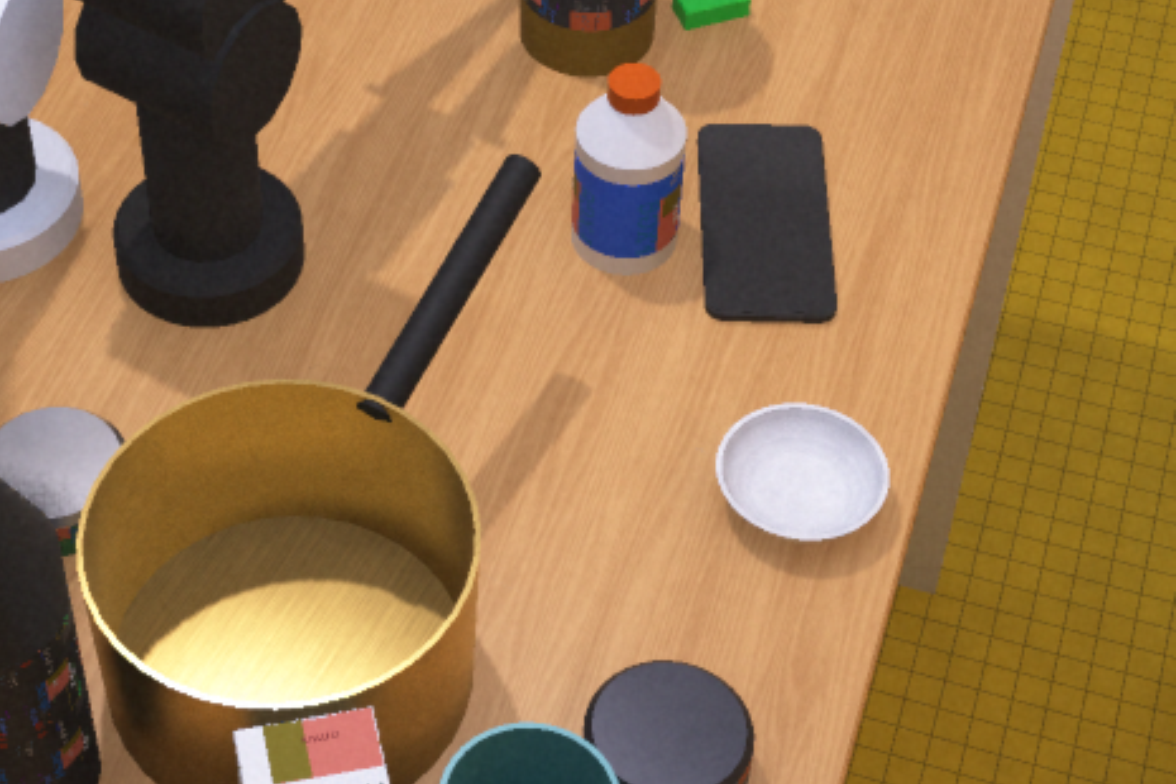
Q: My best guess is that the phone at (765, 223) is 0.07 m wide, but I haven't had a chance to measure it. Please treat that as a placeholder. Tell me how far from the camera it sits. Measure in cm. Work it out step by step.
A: Actual span ≈ 7.6 cm
Edges: (701, 226), (827, 221)
Span in the image = √((827 − 701)² + (226 − 221)²) = 126 px
Focal length ≈ 2580 px
Depth = focal length × actual span ÷ span in the image = 2580 × 7.6 ÷ 126 = 155.6 cm
